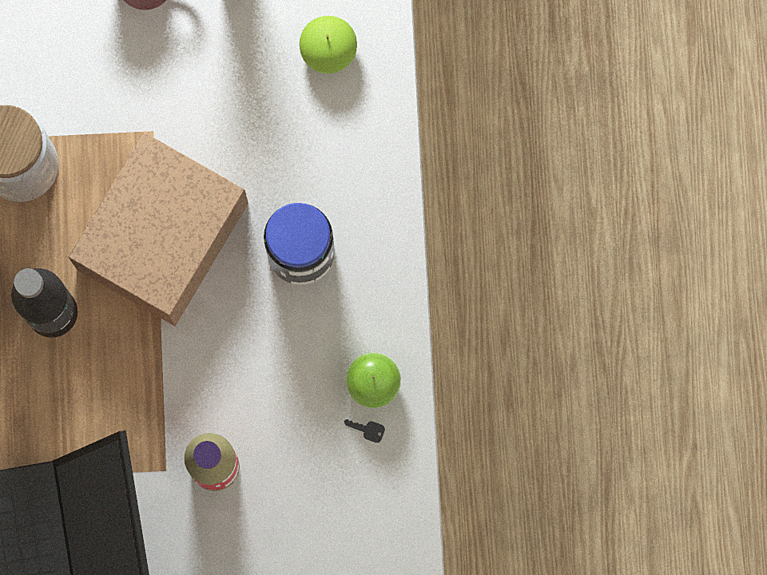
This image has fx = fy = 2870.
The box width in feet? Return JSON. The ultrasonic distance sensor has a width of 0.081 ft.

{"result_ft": 0.5}

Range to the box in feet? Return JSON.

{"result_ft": 10.7}

